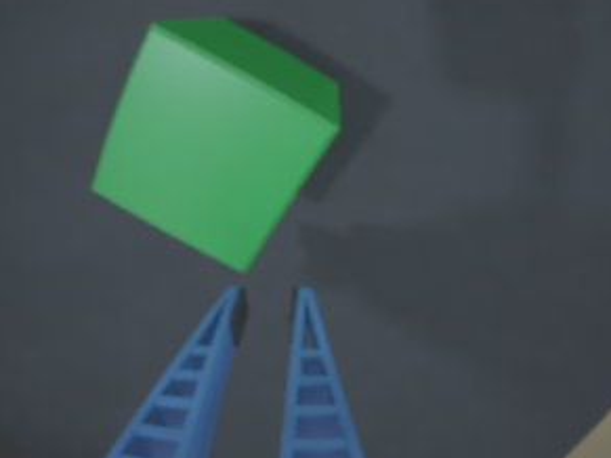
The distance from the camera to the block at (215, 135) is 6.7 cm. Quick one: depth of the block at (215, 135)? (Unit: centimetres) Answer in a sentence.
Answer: It's 6.7 cm away.
